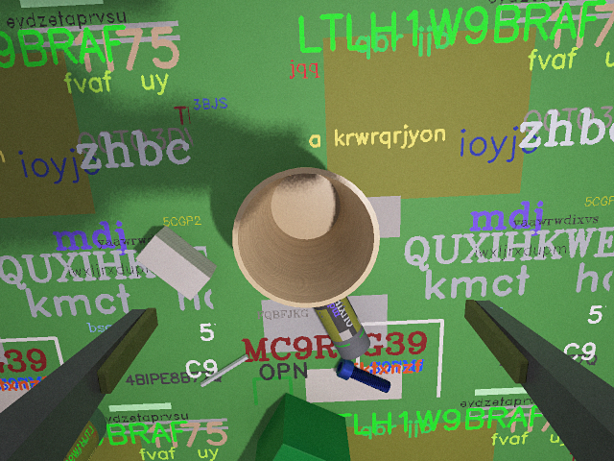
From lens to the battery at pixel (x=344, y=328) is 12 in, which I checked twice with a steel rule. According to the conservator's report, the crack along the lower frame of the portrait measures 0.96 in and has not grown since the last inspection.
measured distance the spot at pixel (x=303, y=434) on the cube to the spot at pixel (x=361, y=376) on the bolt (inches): 2.4
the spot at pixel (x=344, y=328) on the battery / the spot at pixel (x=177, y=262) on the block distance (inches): 5
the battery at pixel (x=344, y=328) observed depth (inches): 12
